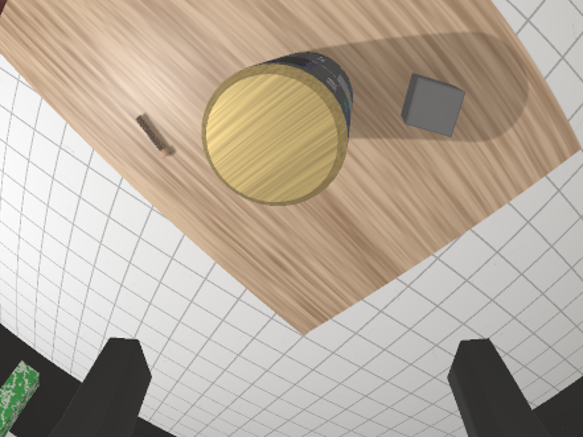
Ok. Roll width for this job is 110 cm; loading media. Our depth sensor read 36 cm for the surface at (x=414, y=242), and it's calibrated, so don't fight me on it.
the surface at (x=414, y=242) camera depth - 36 cm.
